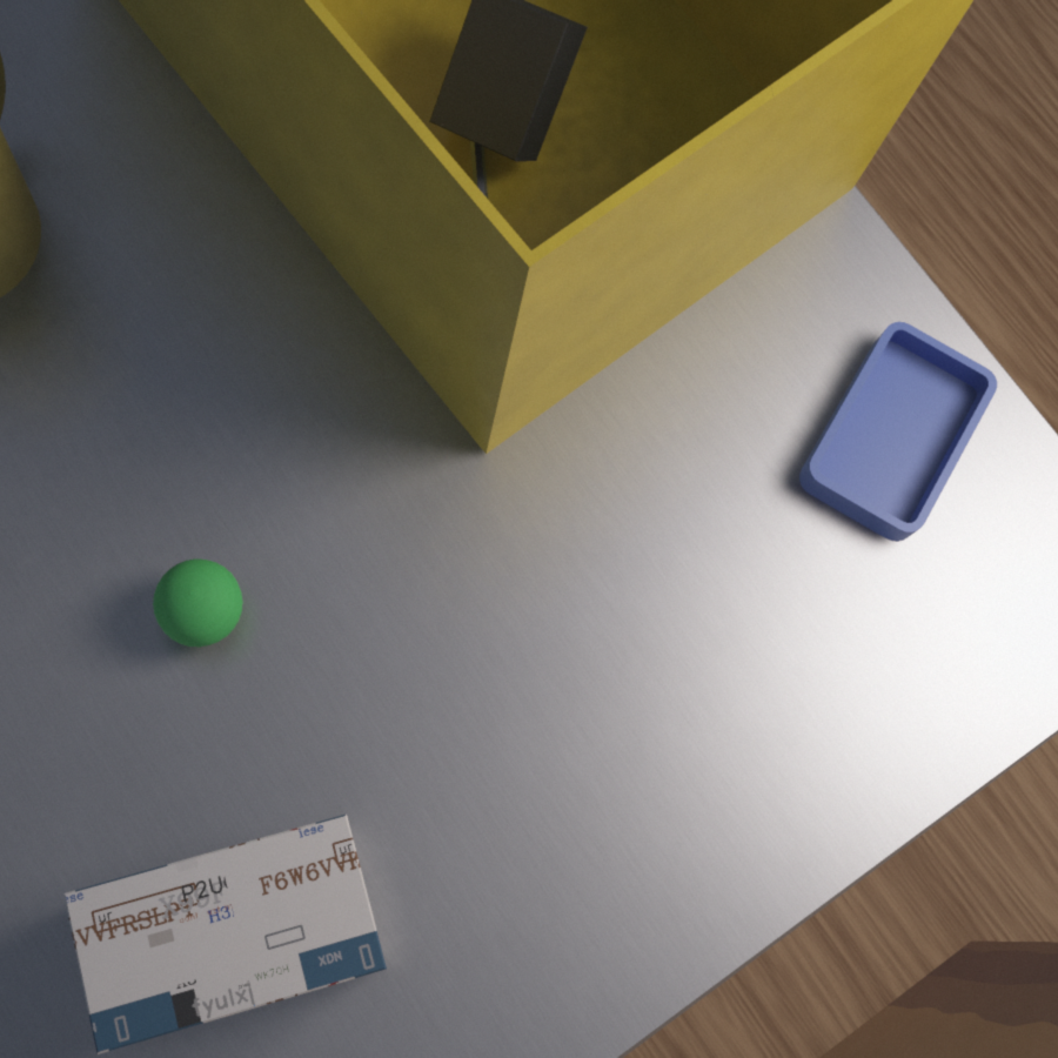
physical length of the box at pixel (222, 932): 12 cm
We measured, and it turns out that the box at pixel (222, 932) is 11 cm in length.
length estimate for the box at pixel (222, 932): 11 cm
